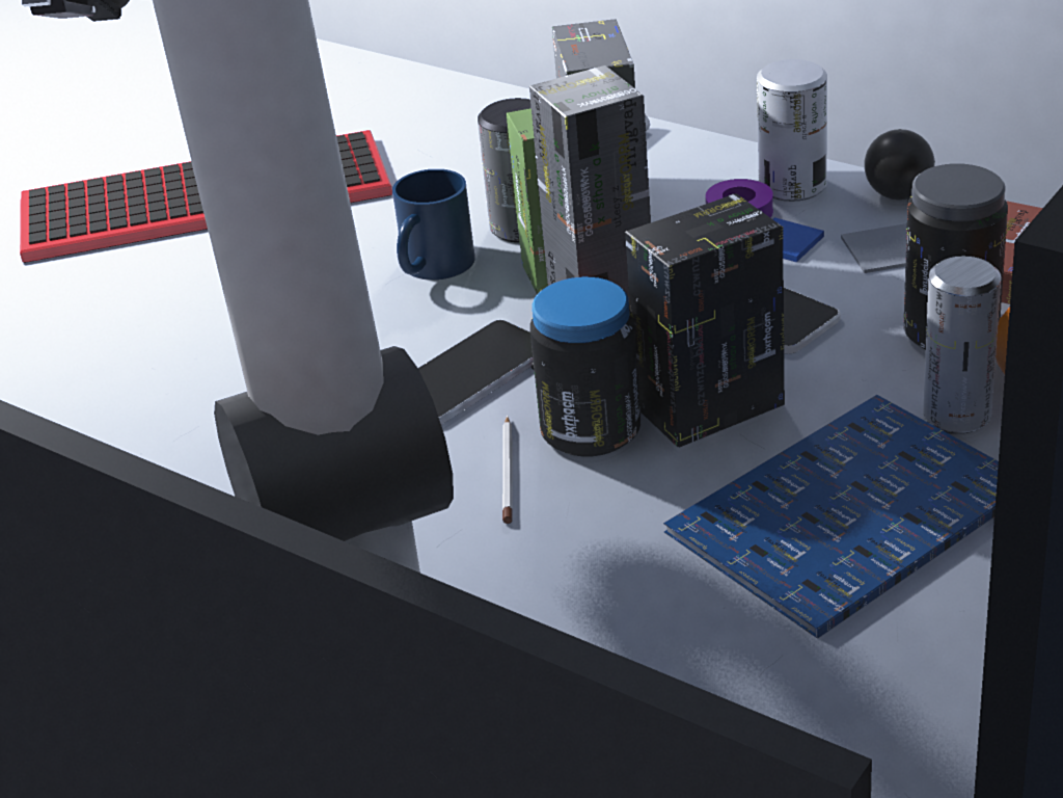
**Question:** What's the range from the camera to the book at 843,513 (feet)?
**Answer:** 4.2 ft

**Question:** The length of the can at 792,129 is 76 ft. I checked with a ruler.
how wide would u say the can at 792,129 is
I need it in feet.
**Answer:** 0.2 ft

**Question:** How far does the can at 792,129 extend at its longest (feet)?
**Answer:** 76 ft can't be right. It looks like about 0.4 ft.

